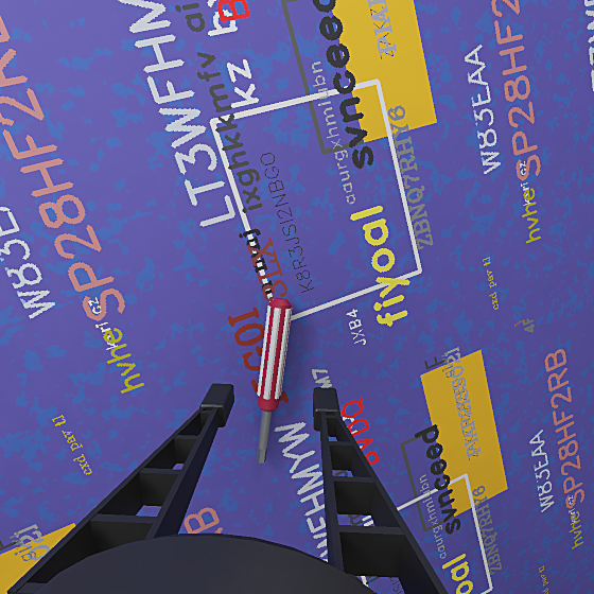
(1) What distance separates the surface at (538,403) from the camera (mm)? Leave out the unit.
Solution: 269
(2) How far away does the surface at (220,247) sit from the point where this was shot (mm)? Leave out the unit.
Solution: 194
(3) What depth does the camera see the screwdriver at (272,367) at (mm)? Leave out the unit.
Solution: 196
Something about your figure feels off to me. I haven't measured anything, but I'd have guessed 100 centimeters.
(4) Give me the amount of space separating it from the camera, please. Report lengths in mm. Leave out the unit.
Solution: 196
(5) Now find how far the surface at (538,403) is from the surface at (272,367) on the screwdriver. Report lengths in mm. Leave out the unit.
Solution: 233
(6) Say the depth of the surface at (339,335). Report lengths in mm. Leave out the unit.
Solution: 220
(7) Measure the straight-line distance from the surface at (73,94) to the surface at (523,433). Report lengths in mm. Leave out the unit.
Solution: 390
